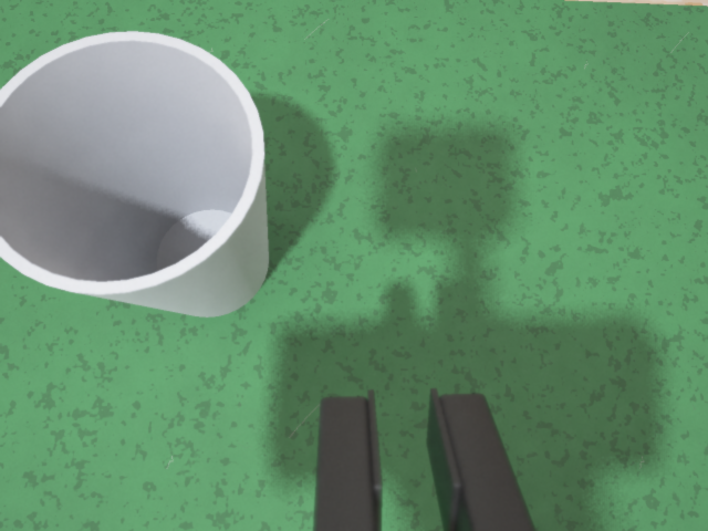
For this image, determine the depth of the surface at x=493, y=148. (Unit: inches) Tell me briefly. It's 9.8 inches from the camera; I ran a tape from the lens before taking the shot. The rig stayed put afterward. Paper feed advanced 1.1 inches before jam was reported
9.8 inches from the camera.
